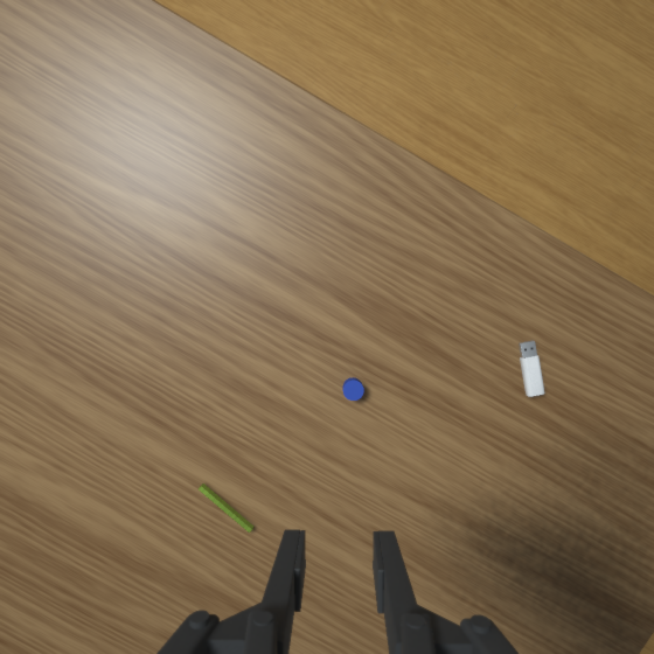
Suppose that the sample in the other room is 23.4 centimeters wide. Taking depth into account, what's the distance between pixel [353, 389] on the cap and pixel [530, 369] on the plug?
14.3 centimeters
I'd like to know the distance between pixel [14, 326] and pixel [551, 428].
45 centimeters
